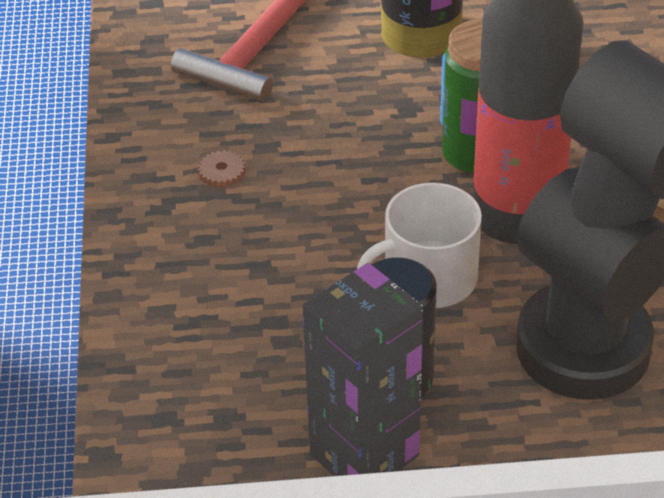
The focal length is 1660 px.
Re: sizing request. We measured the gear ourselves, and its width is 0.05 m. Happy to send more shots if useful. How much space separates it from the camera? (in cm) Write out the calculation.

Actual size = 5.0 cm (given)
Edge pixels: (198, 169), (245, 169)
Size in the image = 245 − 198 = 47 px
Depth = focal length × actual size ÷ size in the image = 1660 × 5.0 ÷ 47 = 176.6 cm
